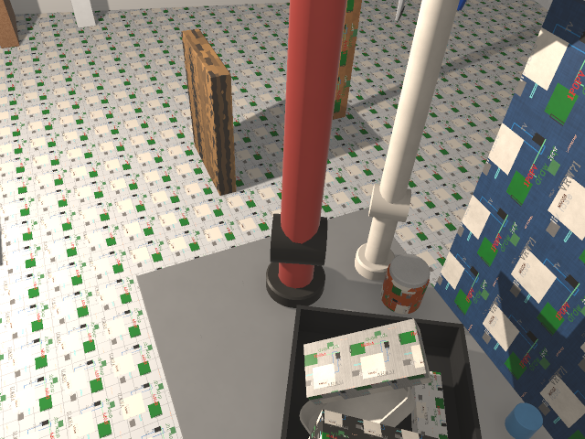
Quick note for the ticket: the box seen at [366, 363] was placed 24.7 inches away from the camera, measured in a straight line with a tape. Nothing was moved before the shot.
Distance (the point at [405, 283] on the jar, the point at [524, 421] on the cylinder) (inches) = 9.3
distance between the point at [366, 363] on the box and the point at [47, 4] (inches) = 119.6
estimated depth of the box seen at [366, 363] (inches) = 24.7
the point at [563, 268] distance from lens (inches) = 37.3
